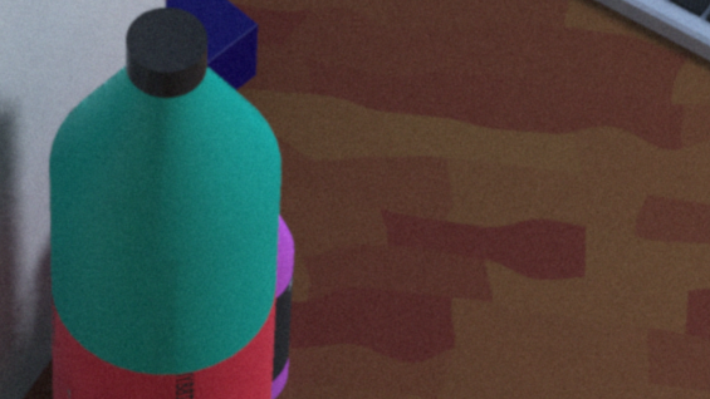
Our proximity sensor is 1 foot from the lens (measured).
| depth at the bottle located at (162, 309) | 6.2 feet |
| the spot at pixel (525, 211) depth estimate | 7.1 feet |
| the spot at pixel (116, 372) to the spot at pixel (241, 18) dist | 0.9 feet |
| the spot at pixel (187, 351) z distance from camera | 6.3 feet |
